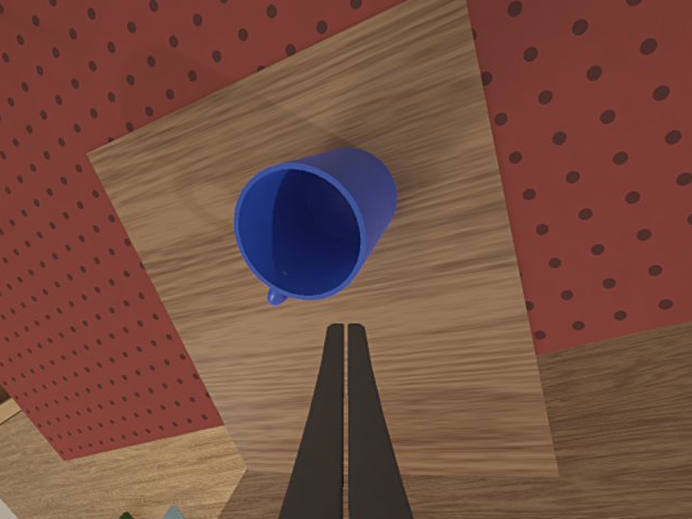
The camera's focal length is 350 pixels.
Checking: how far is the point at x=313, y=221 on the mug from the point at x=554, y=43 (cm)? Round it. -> 20 cm or so.
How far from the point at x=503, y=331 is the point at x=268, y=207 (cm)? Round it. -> About 21 cm apart.
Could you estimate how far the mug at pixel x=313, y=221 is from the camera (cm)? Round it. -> Close to 30 cm.
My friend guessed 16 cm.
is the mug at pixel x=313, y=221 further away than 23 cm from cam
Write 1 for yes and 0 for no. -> 1
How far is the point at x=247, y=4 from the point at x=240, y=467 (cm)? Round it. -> Roughly 230 cm in a straight line.
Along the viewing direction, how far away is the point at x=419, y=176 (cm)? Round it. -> It's 27 cm away.
